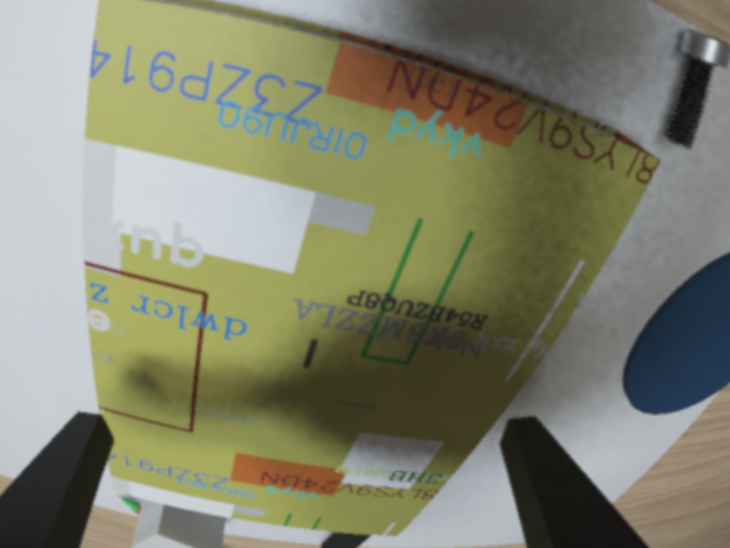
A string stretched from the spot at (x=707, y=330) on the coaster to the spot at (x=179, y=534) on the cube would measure 0.256 m.
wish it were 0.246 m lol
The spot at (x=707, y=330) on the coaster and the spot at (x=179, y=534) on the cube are 0.256 m apart.
